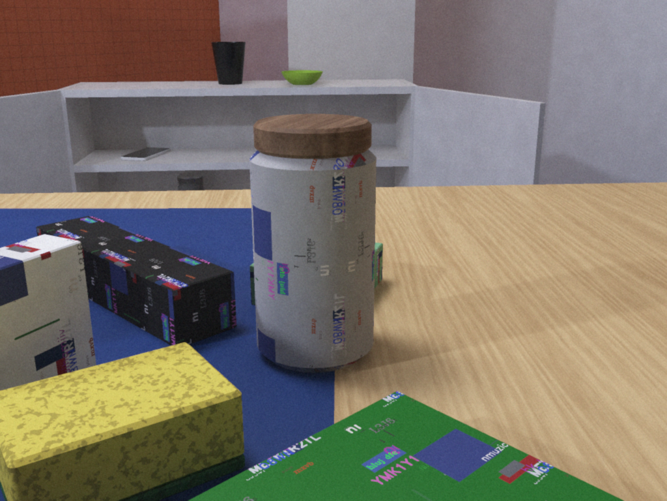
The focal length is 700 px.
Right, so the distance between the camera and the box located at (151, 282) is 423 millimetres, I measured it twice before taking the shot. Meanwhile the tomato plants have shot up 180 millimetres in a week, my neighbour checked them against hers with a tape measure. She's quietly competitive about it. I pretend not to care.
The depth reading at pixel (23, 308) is 327 millimetres.
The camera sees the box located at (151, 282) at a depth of 423 millimetres.
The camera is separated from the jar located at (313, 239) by 361 millimetres.
